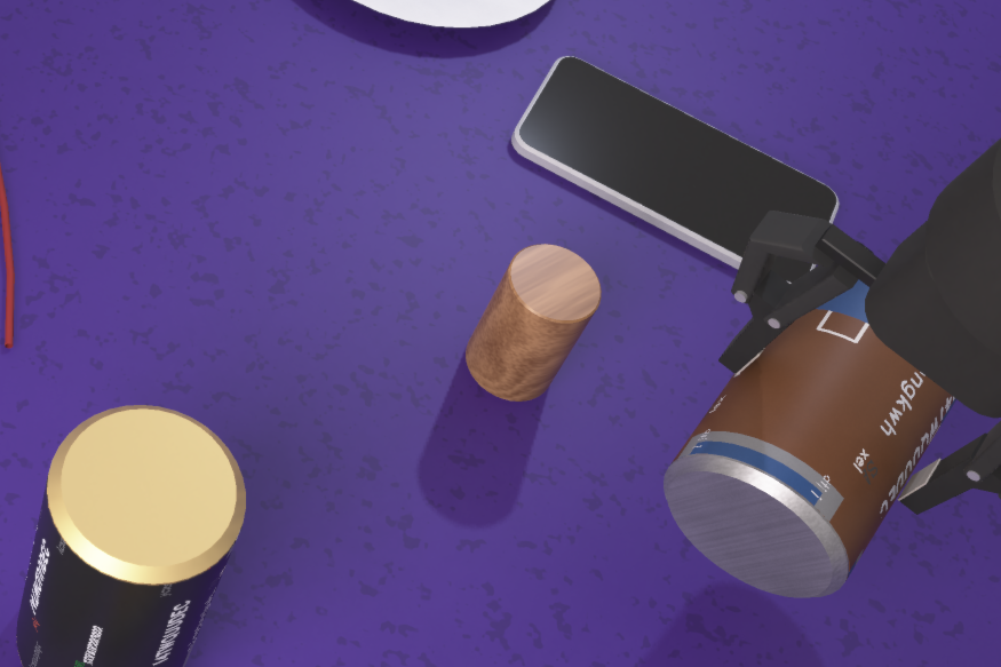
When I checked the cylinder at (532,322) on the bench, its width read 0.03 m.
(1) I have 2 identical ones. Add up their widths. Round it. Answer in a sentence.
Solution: It works out to 0.06 m.
